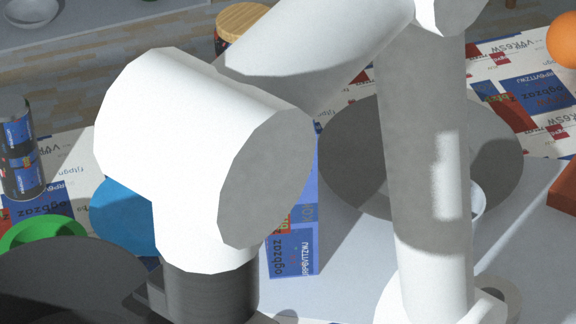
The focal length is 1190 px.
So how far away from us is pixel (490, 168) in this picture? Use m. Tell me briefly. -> 1.48 meters, roughly.
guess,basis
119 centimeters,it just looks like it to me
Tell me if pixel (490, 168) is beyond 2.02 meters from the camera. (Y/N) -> N.
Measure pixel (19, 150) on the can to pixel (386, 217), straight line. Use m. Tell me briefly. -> Roughly 0.44 meters.
